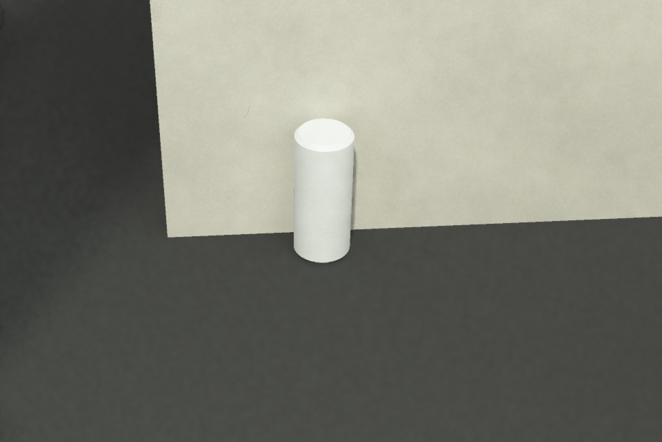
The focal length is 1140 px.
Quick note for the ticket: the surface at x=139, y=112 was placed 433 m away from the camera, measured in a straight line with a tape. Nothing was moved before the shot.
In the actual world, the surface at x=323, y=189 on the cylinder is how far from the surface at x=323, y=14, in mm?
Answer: 52 mm
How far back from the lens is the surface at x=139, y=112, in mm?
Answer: About 433 mm, going by the photo. Is 433 m a typo?
